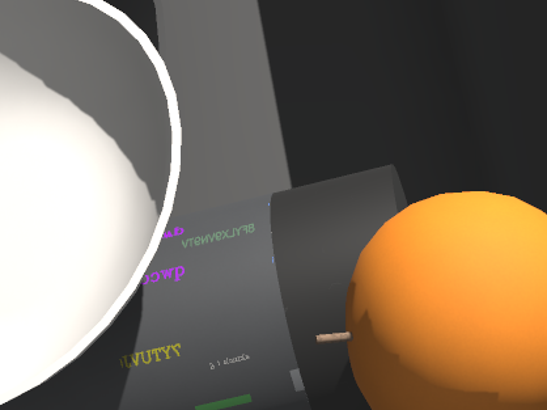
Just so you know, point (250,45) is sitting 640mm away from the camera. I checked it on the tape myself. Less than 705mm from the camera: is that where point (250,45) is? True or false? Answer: True
